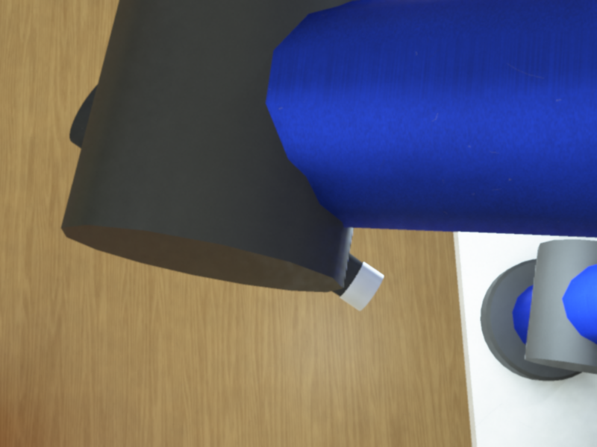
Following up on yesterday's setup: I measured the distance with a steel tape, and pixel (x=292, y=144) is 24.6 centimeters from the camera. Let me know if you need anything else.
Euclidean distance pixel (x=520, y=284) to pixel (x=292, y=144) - 69 centimeters
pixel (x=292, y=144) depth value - 24.6 centimeters
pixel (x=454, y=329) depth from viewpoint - 170.5 centimeters
